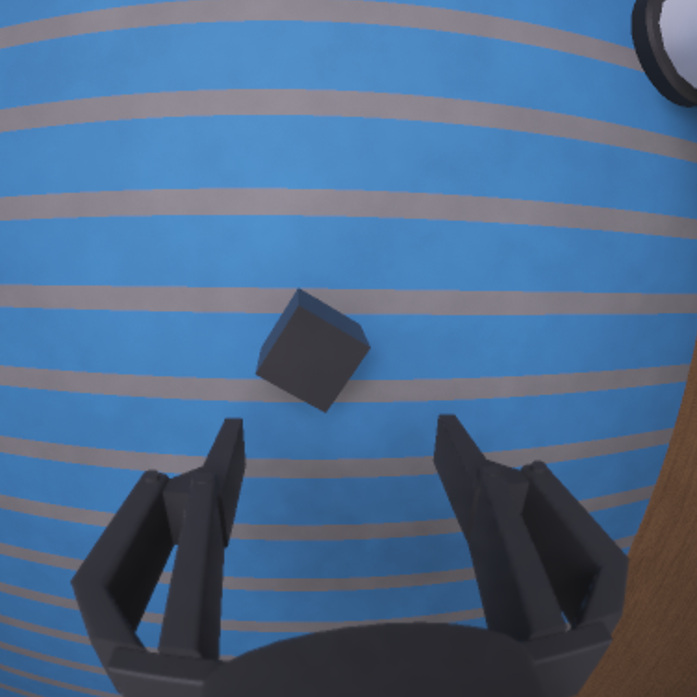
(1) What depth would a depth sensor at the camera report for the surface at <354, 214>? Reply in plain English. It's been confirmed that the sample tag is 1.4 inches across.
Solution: 10 inches.
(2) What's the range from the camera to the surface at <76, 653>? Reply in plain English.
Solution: Approximately 14.1 inches.
